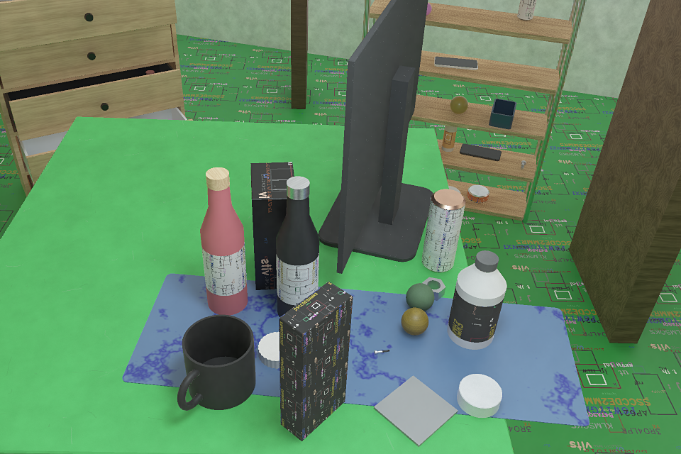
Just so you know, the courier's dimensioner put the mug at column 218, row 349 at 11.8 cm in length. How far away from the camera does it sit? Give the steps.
True span: about 11.8 cm (as stated)
Edges: (215, 315), (217, 409)
Span in pixels = sqrt((217 - 215)^2 + (409 - 315)^2) = 94 px
Focal length: about 670 px
Distance from the camera = focal length * true span / span in pixels = 670 * 11.8 / 94 = 84.1 cm
